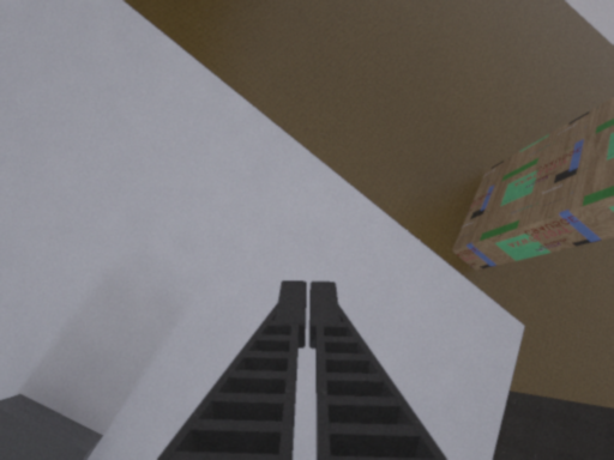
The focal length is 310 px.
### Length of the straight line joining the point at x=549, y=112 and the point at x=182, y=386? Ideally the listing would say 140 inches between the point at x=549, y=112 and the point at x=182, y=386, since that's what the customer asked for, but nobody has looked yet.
105.8 inches

